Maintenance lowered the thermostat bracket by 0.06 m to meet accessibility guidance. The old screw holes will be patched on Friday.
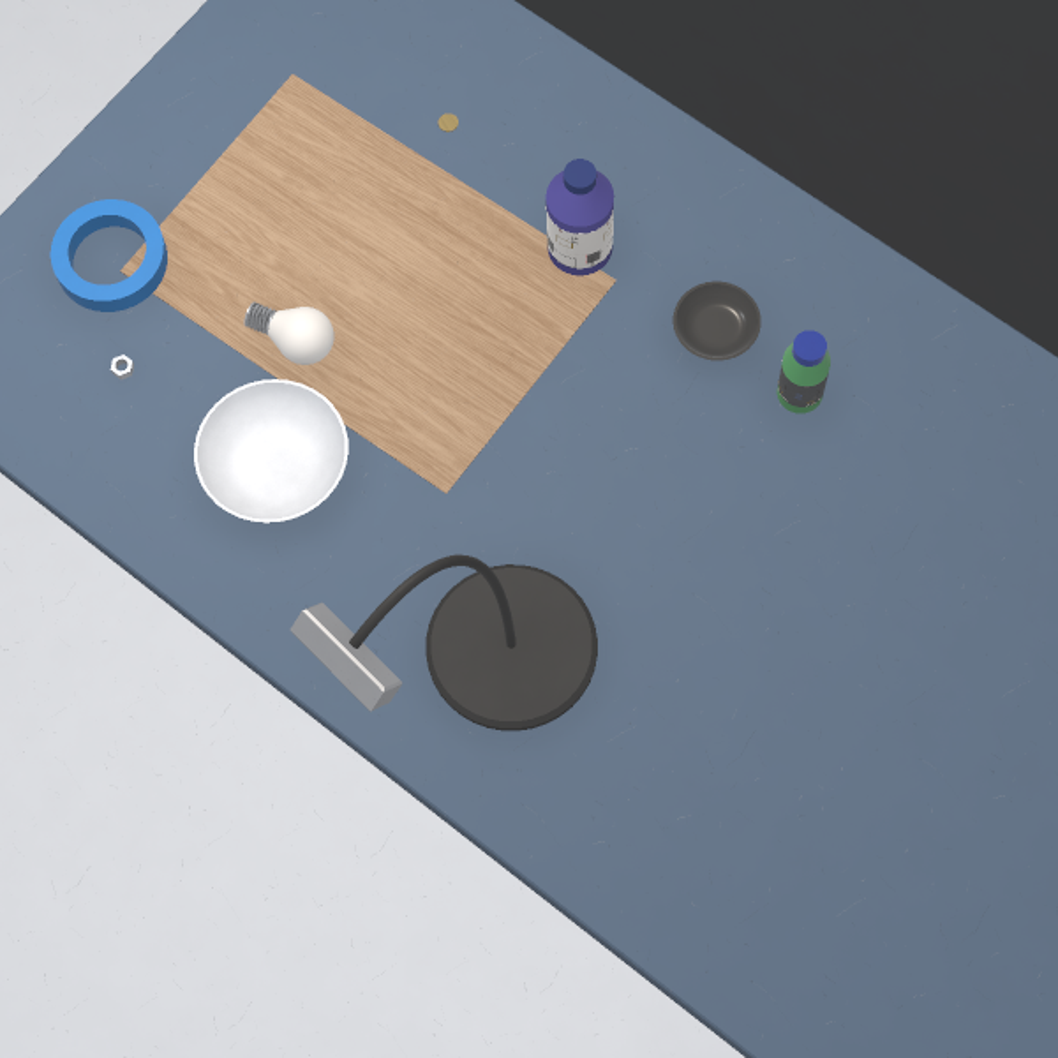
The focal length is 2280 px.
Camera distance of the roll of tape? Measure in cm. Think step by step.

Real size ≈ 10.8 cm
Edges: (58, 280), (159, 230)
Apparent size = √((159 − 58)² + (280 − 230)²) = 113 px
Distance from the camera = focal length × real size / apparent size = 2280 × 10.8 / 113 = 217.9 cm
